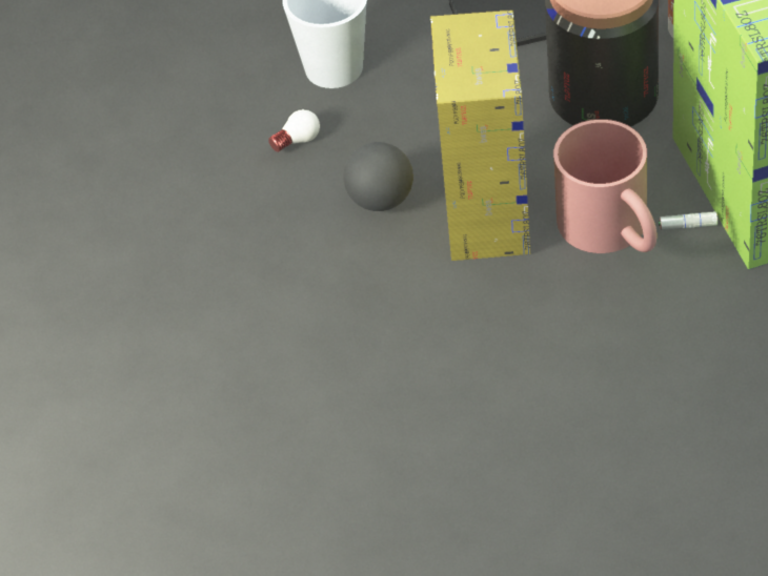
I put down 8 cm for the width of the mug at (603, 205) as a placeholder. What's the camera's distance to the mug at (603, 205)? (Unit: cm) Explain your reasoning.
True span ~ 6.8 cm
Opposite edges: (556, 188), (646, 184)
Span in the image = sqrt((646 - 556)**2 + (188 - 184)**2) = 90 px
Focal length ~ 2450 px
Distance from the camera = focal length * true span / span in the image = 2450 * 6.8 / 90 = 185.1 cm
